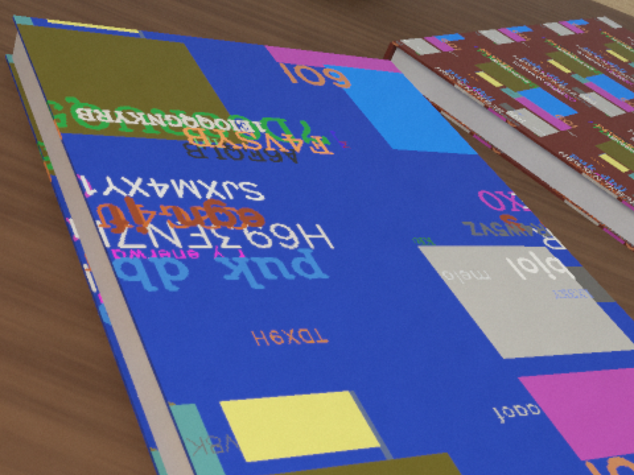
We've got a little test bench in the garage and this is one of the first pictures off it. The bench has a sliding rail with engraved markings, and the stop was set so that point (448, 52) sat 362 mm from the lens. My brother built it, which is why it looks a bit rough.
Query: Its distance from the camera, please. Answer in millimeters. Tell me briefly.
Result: 362 mm.
